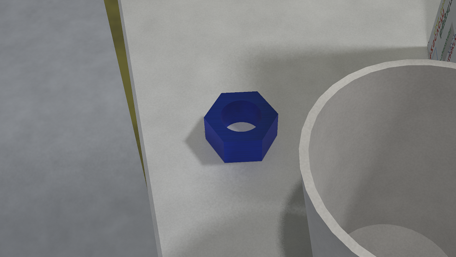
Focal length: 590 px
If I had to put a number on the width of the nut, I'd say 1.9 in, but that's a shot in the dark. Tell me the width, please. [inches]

approx. 1.4 in

